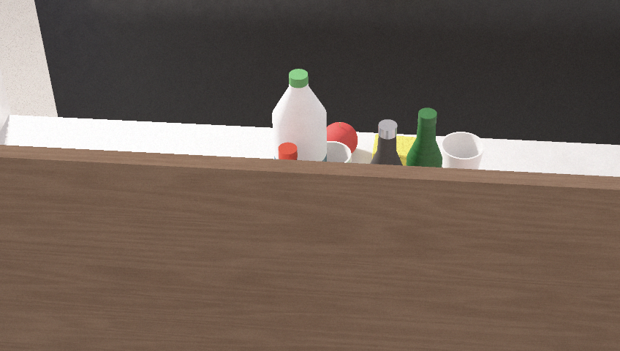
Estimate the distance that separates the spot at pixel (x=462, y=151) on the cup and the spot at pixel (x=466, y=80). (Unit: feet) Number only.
1.4
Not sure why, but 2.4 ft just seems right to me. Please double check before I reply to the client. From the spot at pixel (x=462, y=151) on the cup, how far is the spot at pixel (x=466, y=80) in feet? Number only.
1.4
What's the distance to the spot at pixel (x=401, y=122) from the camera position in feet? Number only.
8.1
